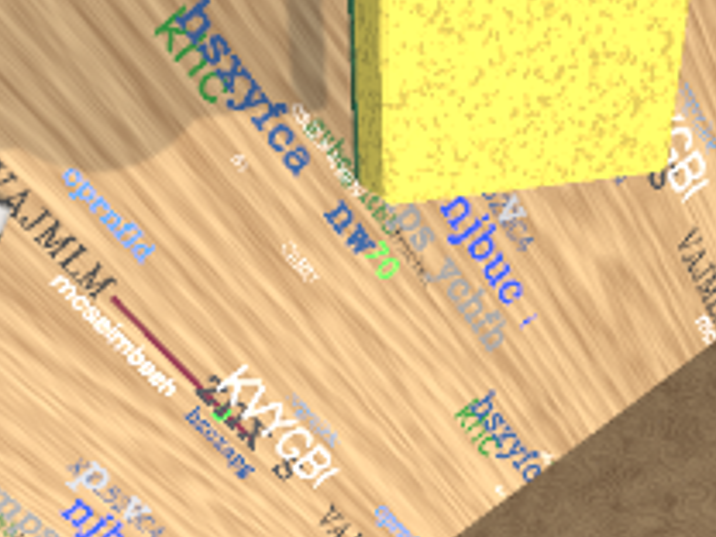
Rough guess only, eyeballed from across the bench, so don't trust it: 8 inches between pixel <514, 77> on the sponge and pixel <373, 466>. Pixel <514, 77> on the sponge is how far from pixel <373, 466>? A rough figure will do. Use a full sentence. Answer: The straight-line distance between pixel <514, 77> on the sponge and pixel <373, 466> is 7 inches.
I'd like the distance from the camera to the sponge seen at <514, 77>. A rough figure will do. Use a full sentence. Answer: Measured from the camera, the sponge seen at <514, 77> is 10 inches away.
